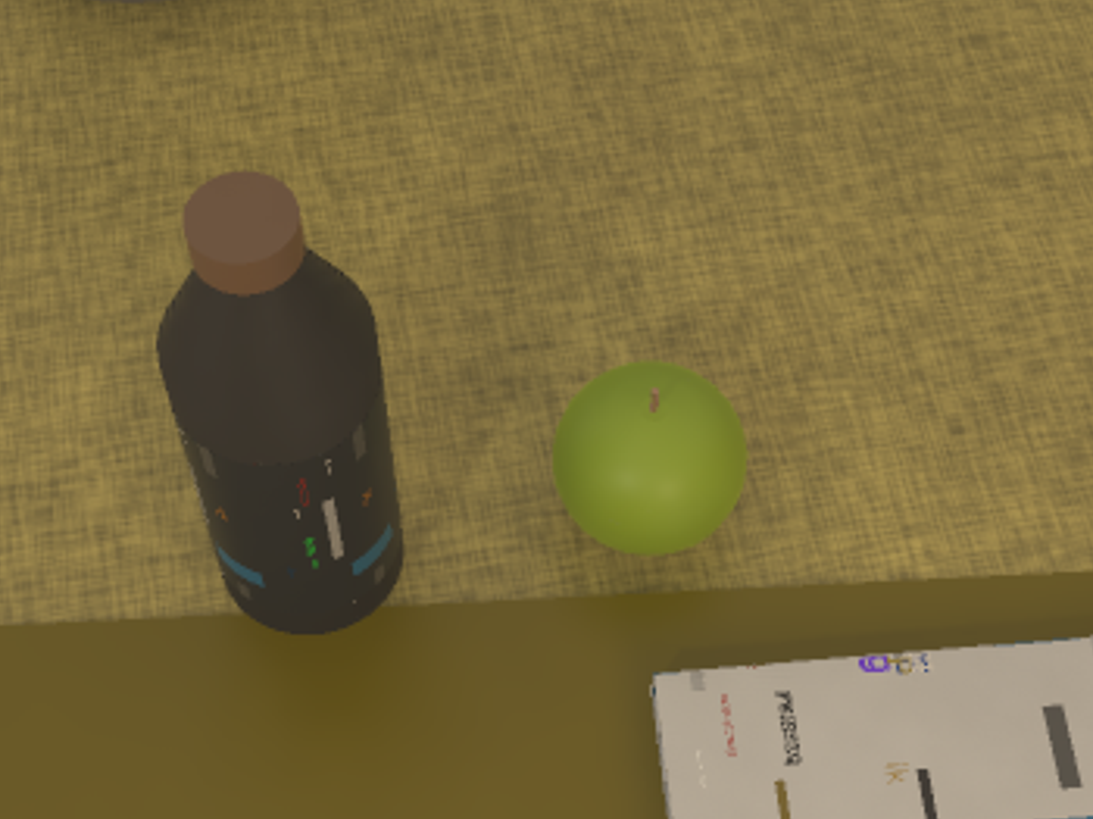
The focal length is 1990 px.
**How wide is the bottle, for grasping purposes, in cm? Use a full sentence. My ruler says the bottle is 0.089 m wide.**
In reality, the bottle is 8.9 centimeters wide.

